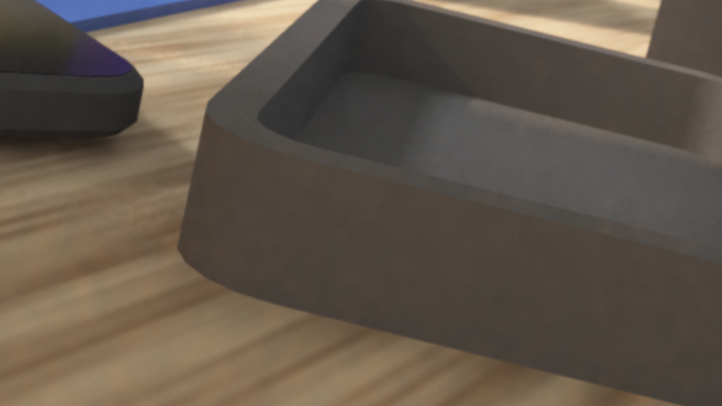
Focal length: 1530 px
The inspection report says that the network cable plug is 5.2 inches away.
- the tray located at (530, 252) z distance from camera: 6 inches
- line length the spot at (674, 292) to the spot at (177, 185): 3 inches
